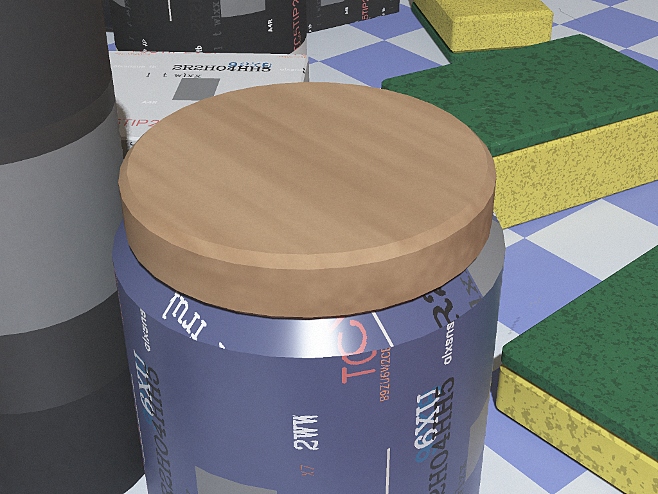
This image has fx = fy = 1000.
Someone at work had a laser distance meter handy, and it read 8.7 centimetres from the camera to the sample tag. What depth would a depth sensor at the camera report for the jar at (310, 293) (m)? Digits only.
0.186

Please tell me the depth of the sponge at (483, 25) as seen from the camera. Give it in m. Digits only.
0.519

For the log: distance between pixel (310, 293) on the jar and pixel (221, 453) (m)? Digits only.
0.046

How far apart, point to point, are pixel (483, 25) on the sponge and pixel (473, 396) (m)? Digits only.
0.336

